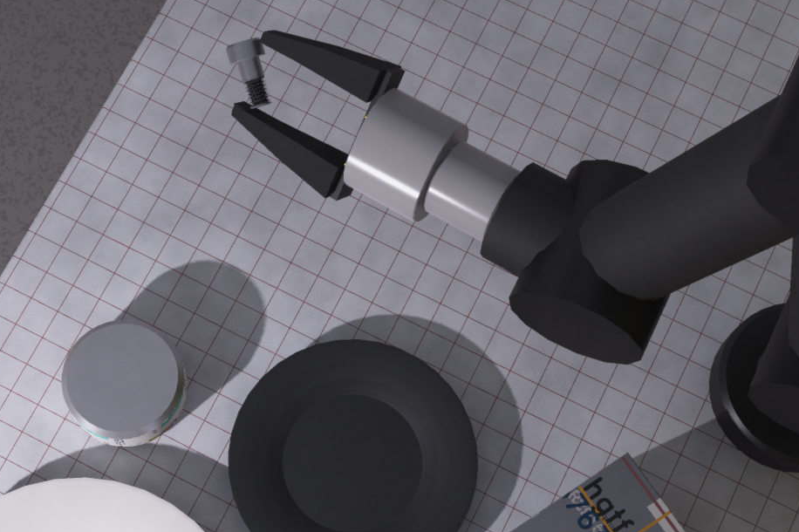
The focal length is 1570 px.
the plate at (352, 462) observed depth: 109.4cm
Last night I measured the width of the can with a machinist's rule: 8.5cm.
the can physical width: 8.5cm
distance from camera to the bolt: 103.7cm
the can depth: 107.6cm
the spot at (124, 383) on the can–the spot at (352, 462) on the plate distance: 16.8cm
